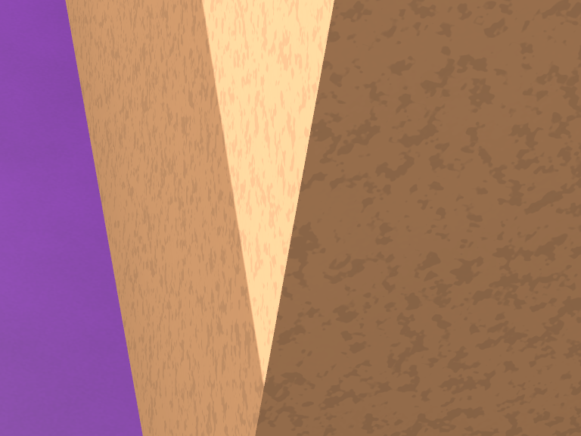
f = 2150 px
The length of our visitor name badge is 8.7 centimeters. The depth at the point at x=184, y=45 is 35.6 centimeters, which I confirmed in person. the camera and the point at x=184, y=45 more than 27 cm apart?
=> yes
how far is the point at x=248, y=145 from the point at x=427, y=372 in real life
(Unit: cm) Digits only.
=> 4.1
